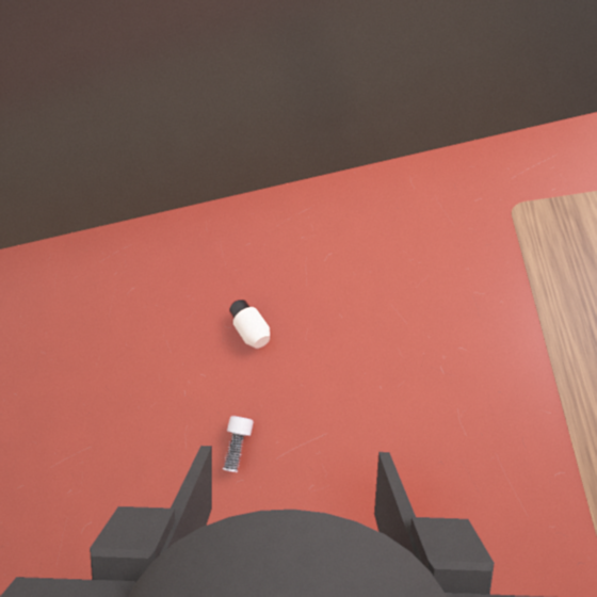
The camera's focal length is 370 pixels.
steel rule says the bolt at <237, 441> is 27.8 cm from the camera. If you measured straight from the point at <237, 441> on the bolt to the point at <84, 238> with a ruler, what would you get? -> 32.5 cm
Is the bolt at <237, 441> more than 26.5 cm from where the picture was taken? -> yes
